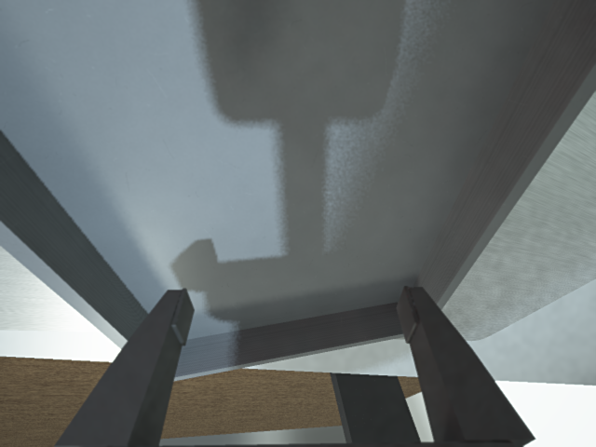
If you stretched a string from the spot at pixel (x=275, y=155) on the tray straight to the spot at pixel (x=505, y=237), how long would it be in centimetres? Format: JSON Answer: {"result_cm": 16.7}
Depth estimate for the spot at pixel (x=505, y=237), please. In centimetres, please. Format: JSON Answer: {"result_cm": 20.6}
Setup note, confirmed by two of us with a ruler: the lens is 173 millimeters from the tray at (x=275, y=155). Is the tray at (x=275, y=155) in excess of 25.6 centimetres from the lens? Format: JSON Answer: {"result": false}
